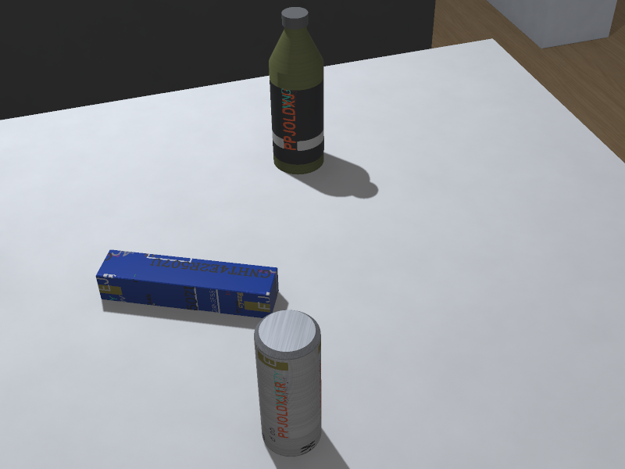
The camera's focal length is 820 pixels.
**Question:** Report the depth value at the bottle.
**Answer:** 966 millimetres

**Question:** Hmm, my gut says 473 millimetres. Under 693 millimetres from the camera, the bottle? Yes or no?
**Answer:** no

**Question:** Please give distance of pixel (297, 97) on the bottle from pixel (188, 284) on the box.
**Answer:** 270 millimetres

